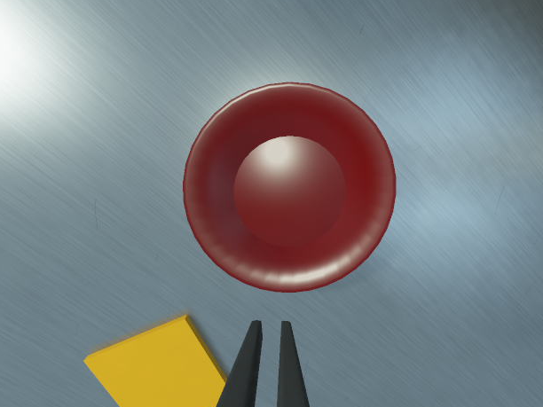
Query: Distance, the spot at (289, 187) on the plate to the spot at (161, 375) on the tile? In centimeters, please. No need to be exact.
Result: About 22 cm, straight-line.
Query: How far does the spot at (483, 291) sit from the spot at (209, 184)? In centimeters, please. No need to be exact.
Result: Looks like 28 cm.
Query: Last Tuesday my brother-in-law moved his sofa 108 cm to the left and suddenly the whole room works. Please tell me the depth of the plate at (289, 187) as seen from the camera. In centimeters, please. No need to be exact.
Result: Approximately 22 cm.
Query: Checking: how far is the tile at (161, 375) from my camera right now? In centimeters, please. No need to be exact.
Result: It's 26 cm away.
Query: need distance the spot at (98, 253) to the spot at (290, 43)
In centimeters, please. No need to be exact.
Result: I'd say 23 cm.
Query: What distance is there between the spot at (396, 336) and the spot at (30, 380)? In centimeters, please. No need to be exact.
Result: Roughly 36 cm.
